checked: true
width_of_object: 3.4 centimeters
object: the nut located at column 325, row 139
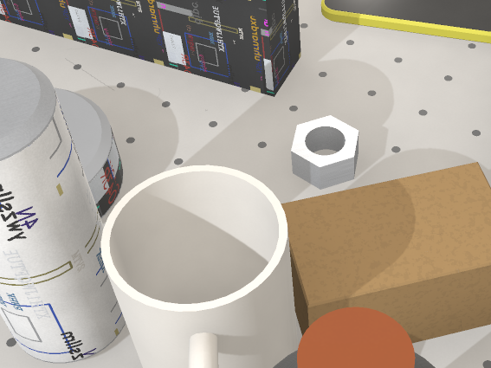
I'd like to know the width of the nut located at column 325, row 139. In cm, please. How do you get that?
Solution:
Actual size = 3.4 cm (as stated)
No estimate is needed, so the answer is 3.4 cm.
